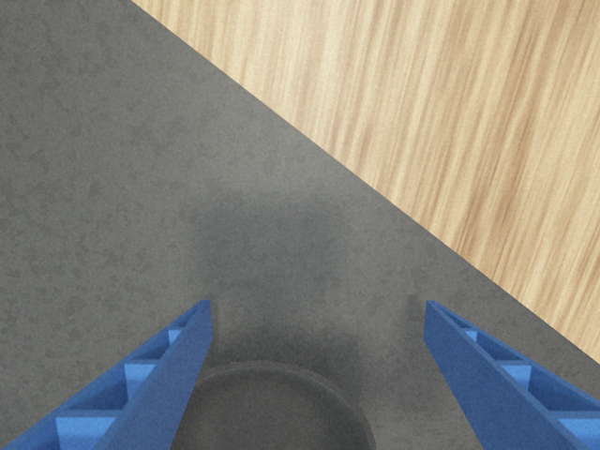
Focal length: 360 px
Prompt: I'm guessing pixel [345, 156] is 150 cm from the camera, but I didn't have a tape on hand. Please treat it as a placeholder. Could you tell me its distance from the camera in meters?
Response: Looks like 0.156 metres.

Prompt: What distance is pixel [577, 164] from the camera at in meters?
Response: I'd estimate 0.157 metres.

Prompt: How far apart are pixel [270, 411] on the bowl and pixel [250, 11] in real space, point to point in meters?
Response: approx 0.181 metres

